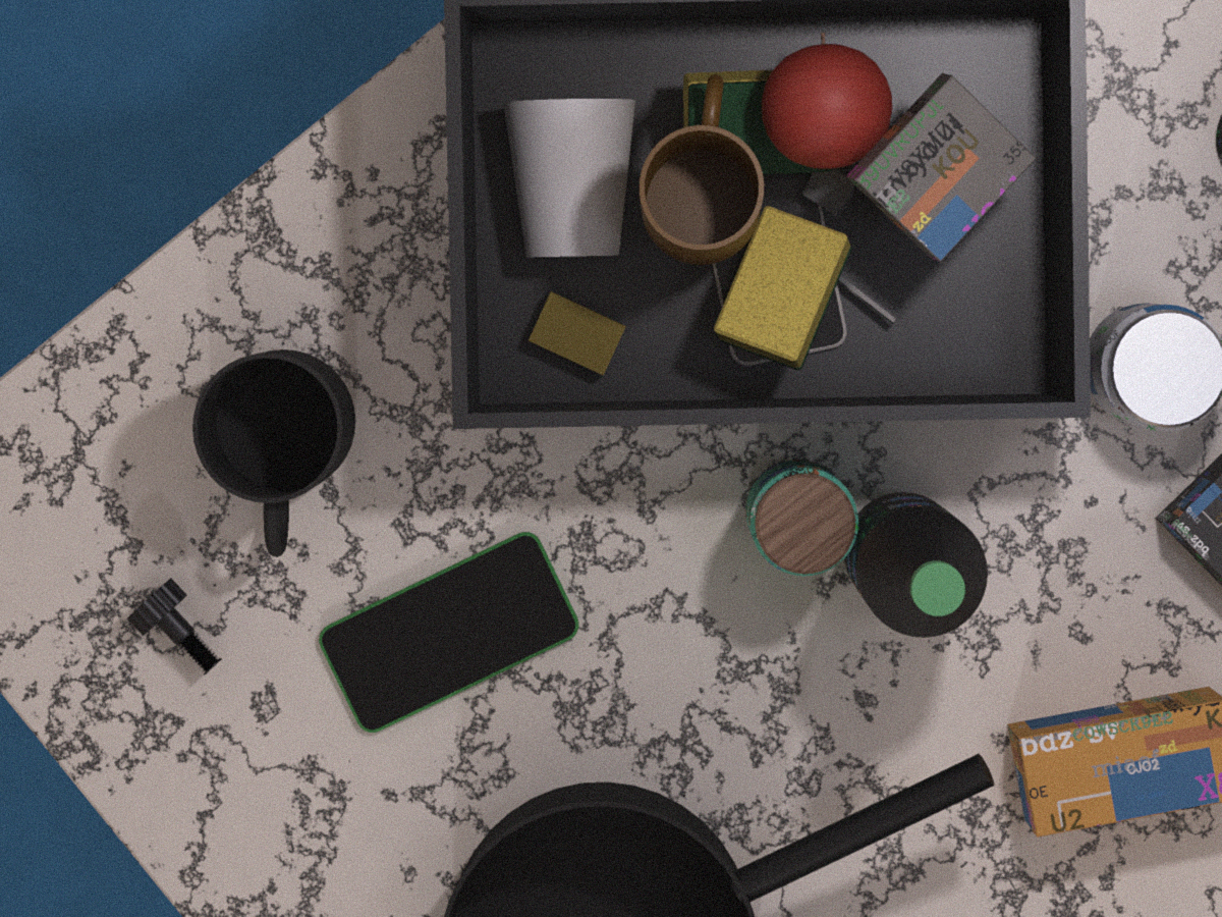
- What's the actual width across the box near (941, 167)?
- 0.3 feet.
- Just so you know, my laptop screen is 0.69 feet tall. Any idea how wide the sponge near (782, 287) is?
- 0.2 feet.
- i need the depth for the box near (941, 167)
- 7.7 feet.
